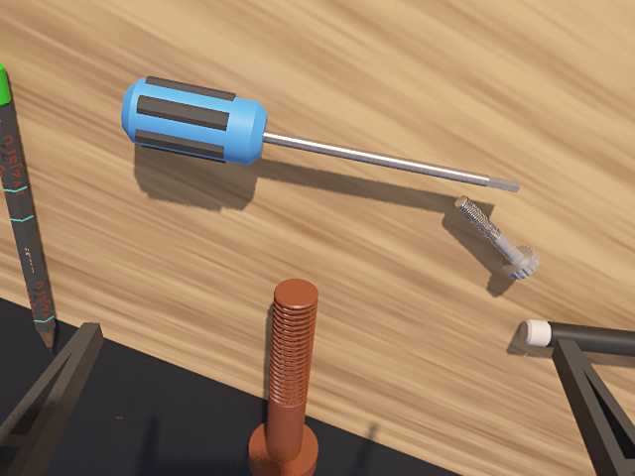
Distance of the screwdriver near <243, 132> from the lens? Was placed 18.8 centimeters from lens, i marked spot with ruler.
18.8 centimeters
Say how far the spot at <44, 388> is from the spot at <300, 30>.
13.4 centimeters
